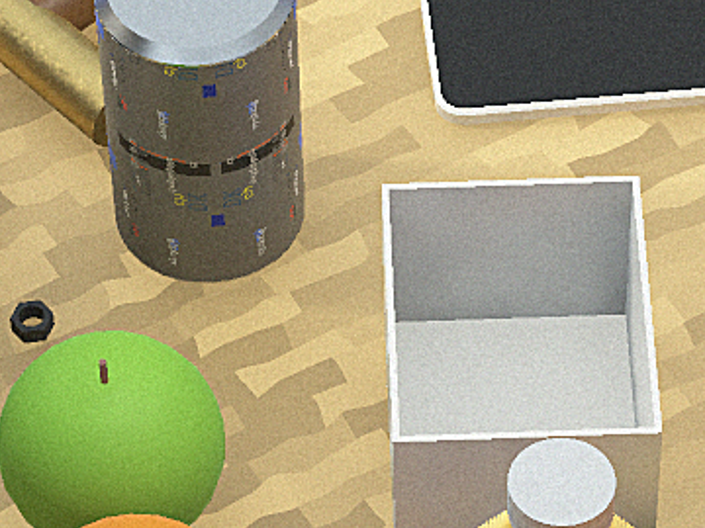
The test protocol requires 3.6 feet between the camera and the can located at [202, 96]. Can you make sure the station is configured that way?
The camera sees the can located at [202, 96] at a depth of 4.6 feet.
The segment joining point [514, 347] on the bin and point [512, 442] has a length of 0.4 feet.
